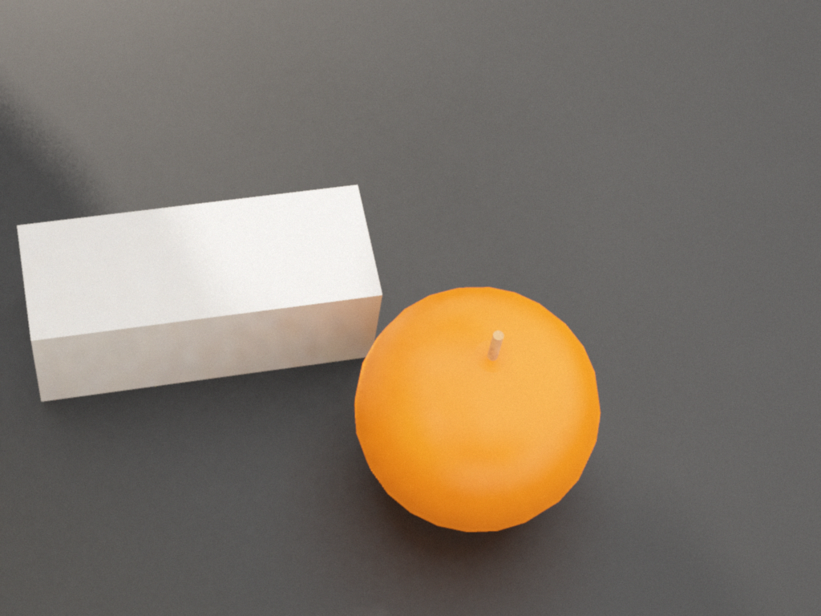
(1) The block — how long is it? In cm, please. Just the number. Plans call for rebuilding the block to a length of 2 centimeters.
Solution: 8.6
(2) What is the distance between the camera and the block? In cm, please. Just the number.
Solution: 45.7
